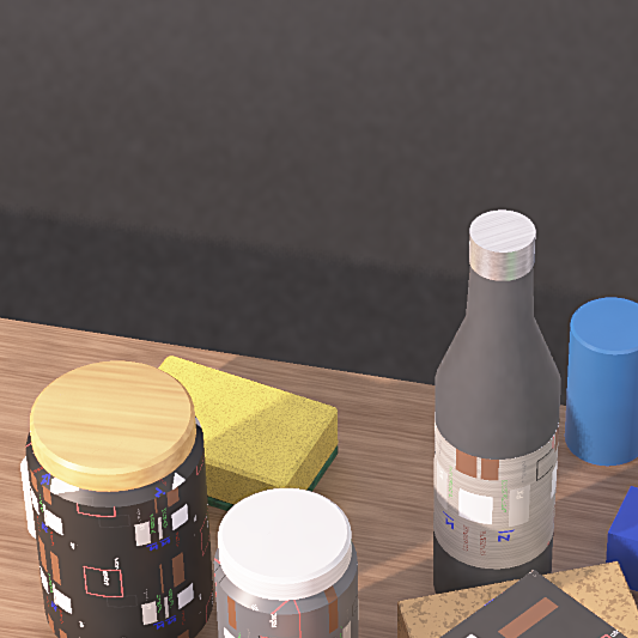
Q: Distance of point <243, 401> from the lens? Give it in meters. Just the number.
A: 1.55
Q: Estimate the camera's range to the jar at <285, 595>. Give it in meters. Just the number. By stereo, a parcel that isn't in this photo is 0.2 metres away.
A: 1.37
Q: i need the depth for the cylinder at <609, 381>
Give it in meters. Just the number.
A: 1.52
